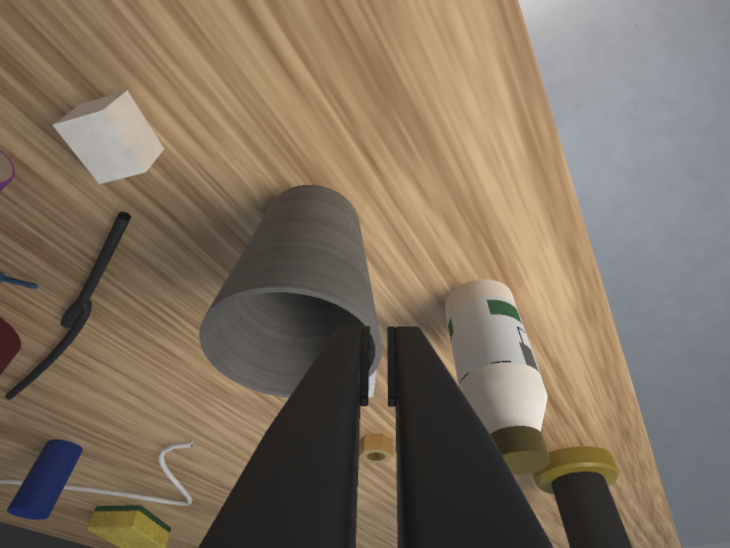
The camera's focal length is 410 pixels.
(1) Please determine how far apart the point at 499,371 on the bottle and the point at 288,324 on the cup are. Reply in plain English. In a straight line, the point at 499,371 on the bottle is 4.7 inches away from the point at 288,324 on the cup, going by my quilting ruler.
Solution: 4.7 inches, going by the figure you gave.
